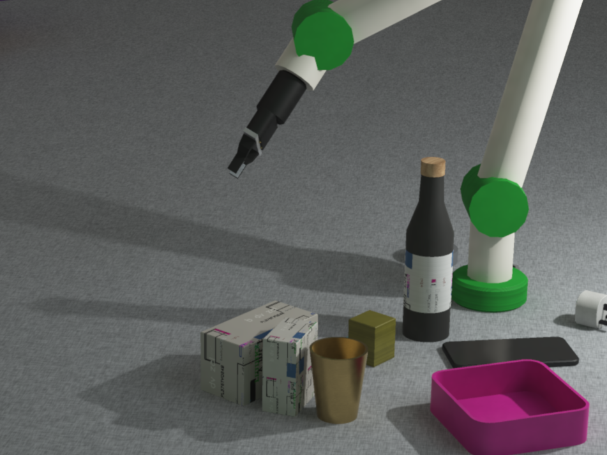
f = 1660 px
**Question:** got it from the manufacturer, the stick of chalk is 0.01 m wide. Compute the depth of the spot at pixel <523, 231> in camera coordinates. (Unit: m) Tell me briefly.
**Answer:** About 2.5 m.

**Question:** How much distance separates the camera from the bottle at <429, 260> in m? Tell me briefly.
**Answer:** Somewhere near 2.06 m.

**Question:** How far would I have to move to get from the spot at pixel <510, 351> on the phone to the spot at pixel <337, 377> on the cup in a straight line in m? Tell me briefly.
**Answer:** Close to 0.3 m.

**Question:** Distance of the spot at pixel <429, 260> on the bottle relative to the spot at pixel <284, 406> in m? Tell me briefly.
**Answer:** Just about 0.3 m.

